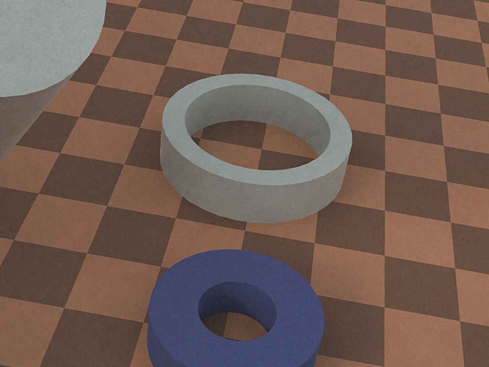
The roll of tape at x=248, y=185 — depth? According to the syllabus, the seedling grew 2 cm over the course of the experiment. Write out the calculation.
True size ≈ 9.4 cm
Endpoints: (161, 135), (347, 161)
Size in the image = sqrt((347 - 161)^2 + (161 - 135)^2) = 188 px
Focal length ≈ 830 px
Depth = focal length * true size / size in the image = 830 * 9.4 / 188 = 41.5 cm
